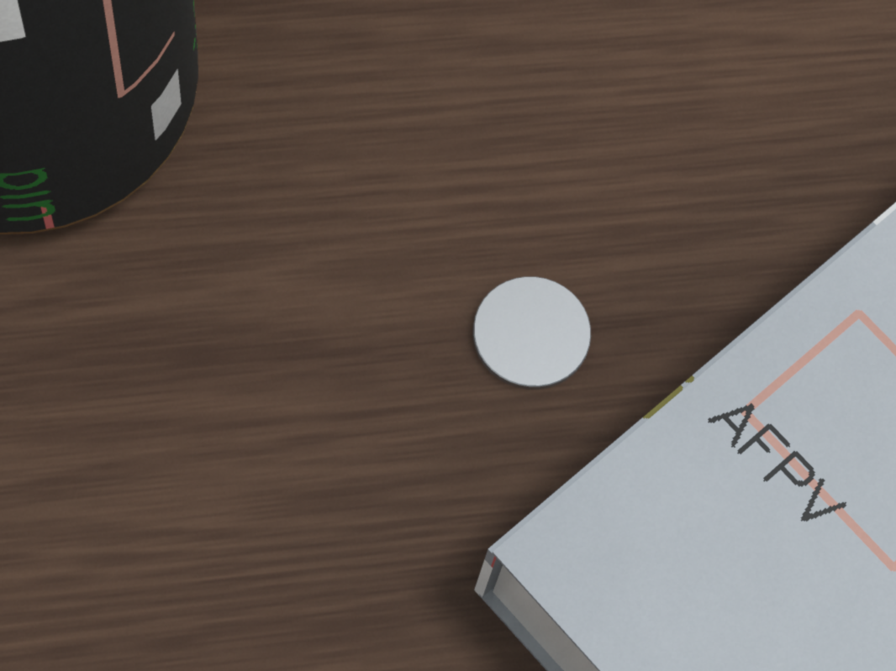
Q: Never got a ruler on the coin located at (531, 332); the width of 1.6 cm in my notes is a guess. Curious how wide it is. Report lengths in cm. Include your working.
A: Distance from the camera: about 39.2 cm
Edge pixels: (473, 332), (590, 332)
Size in pixels = 590 - 473 = 117 px
Focal length: about 2150 px
True size = distance from the camera * size in pixels / focal length = 39.2 * 117 / 2150 = 2.1 cm
